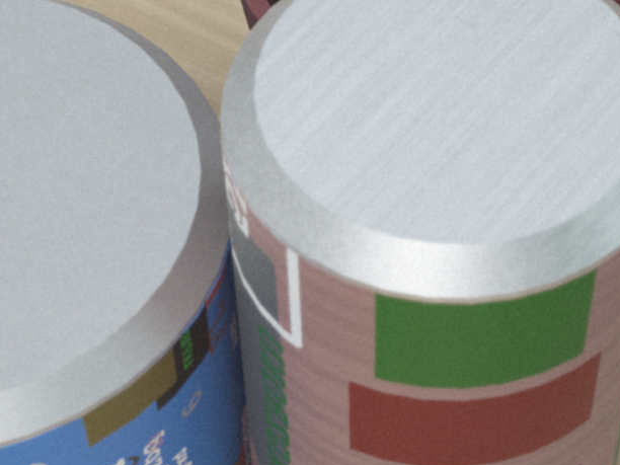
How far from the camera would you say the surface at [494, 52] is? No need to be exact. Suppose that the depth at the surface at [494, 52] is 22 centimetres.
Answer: 22 centimetres
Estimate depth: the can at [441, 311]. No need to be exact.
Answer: 21 centimetres
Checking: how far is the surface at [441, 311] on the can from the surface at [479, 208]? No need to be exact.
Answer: 1 centimetre
